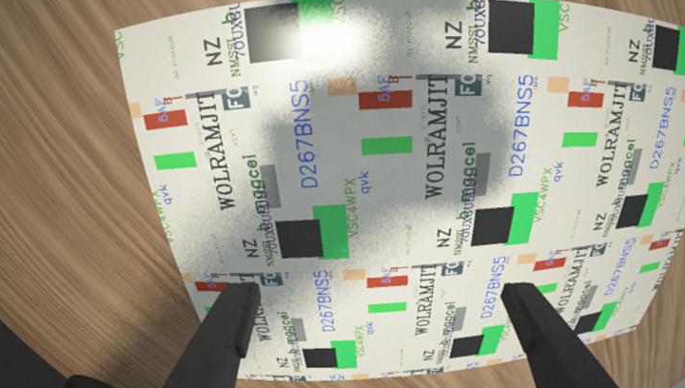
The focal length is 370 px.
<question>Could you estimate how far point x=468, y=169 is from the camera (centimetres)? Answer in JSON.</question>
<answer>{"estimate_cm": 14.4}</answer>
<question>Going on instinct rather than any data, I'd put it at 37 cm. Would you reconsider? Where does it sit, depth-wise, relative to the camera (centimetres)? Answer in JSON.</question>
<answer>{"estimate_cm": 14.4}</answer>
